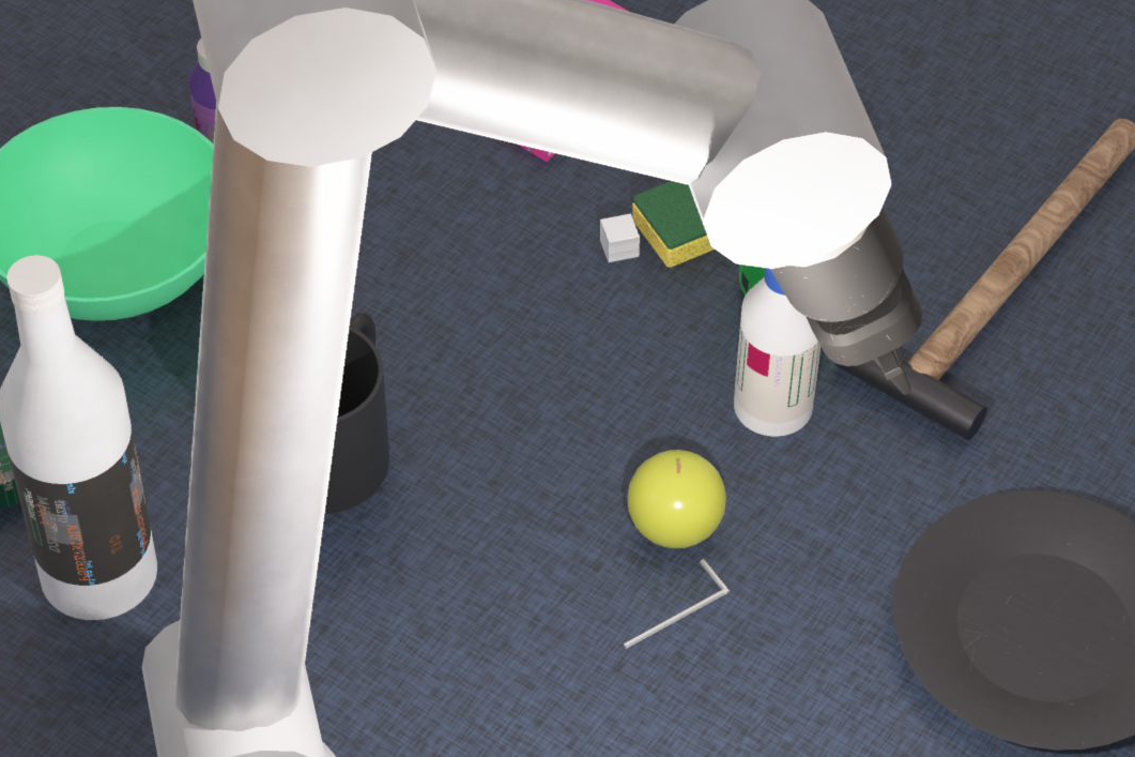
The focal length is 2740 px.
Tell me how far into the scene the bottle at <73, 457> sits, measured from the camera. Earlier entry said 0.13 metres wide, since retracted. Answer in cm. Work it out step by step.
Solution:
Actual span ≈ 7.5 cm
Edges: (7, 452), (130, 422)
Span in pixels = √((130 - 7)² + (452 - 422)²) = 127 px
Depth = focal length × actual span / span in pixels = 2740 × 7.5 / 127 = 161.8 cm
